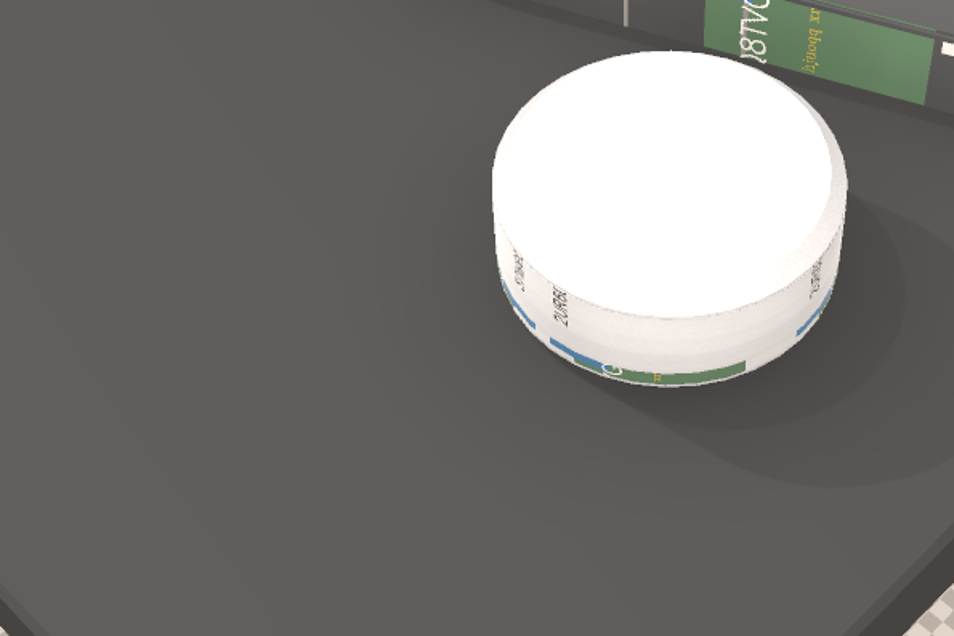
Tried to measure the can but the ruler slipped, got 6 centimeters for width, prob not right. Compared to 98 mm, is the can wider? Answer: Nope.
